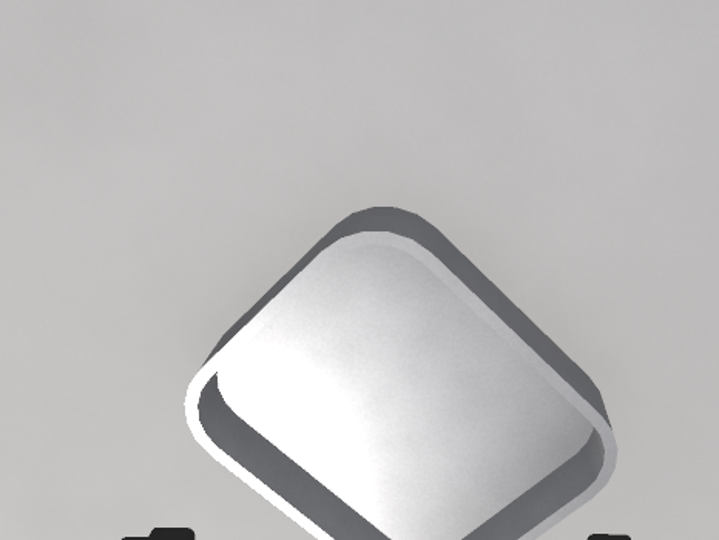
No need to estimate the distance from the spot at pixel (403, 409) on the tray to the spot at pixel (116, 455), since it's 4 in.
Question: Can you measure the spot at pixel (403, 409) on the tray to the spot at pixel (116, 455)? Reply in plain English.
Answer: The answer is 4 in.

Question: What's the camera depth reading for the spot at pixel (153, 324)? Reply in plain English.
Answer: The depth is 9 in.

